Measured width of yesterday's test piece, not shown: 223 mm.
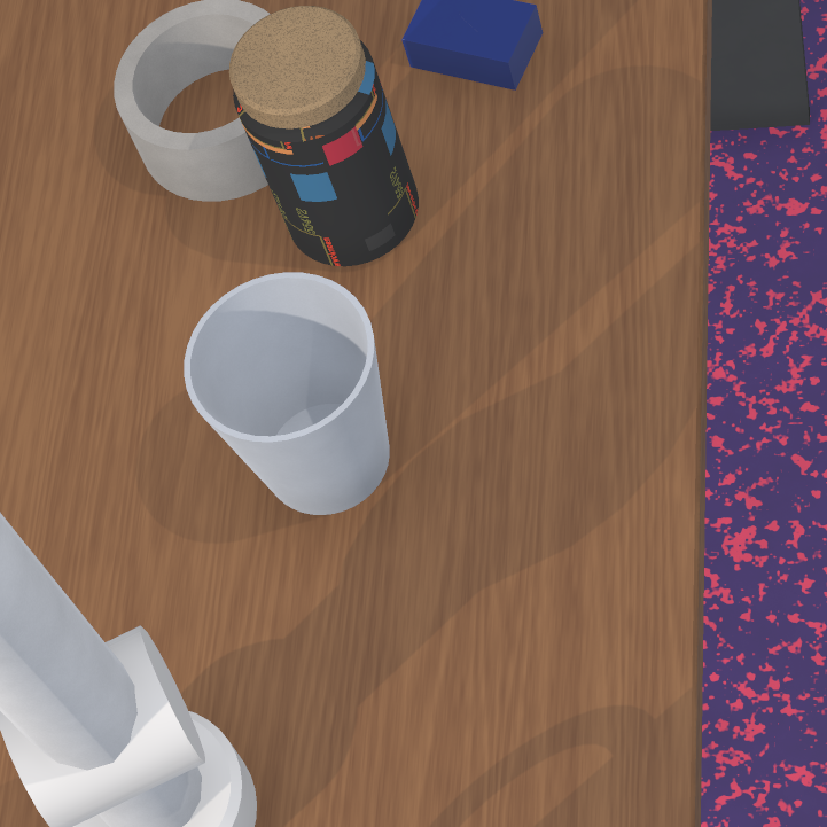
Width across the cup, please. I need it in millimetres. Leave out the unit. 115
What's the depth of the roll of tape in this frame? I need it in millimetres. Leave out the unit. 1284
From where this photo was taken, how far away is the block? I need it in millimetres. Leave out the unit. 1234
